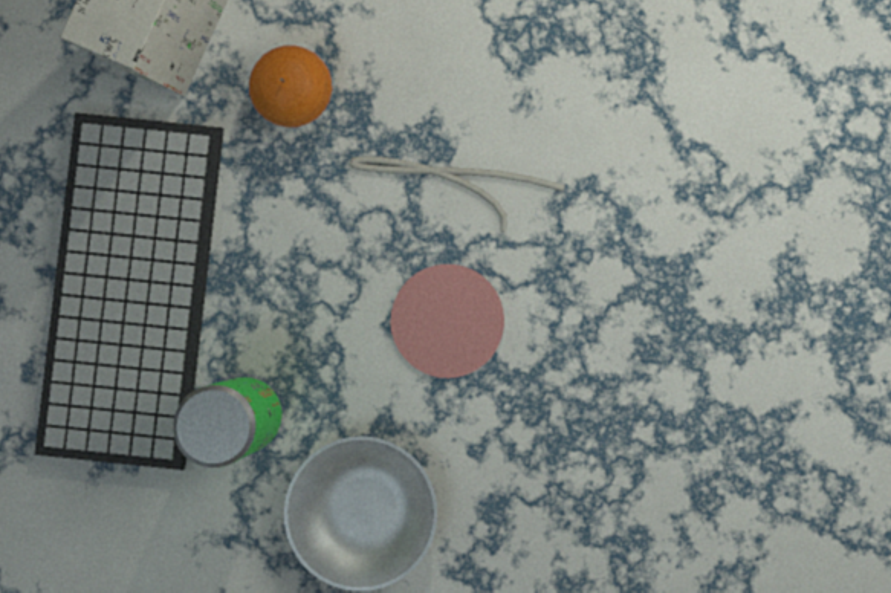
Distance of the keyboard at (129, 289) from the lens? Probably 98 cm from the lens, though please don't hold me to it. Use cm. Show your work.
Actual size ~ 29.9 cm
Edges: (109, 462), (148, 120)
Apparent size = sqrt((148 - 109)**2 + (462 - 120)**2) = 344 px
Focal length ~ 1490 px
Distance from the camera = focal length * actual size / apparent size = 1490 * 29.9 / 344 = 129.5 cm
